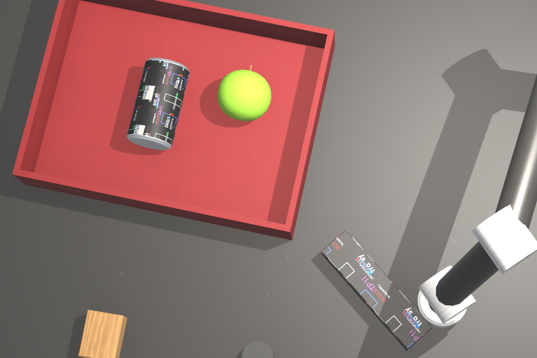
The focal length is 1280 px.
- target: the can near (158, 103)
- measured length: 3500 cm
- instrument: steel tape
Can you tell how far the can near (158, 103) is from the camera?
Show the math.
3500 cm can't be right, so I'll go by the picture.
Physical size ≈ 12.9 cm
Edges: (147, 147), (169, 60)
Size in the image = √((169 − 147)² + (147 − 60)²) = 90 px
Distance = focal length × physical size ÷ size in the image = 1280 × 12.9 ÷ 90 = 183.5 cm
